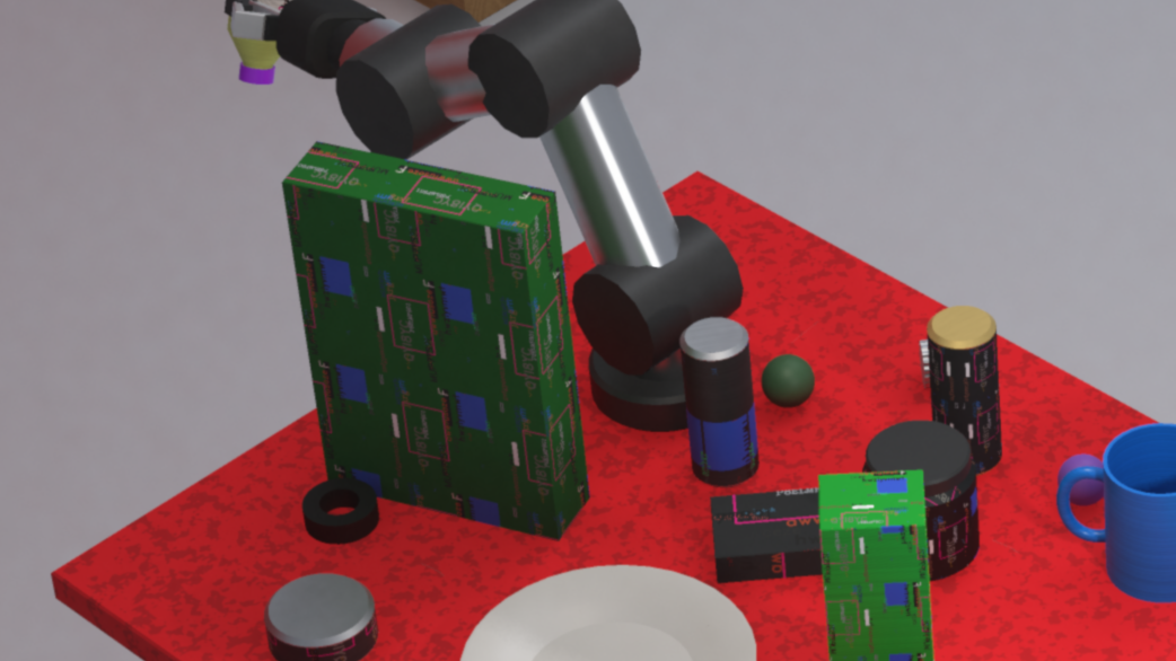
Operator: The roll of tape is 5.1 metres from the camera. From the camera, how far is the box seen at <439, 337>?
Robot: Approx. 5 metres
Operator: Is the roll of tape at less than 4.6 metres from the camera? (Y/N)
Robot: N
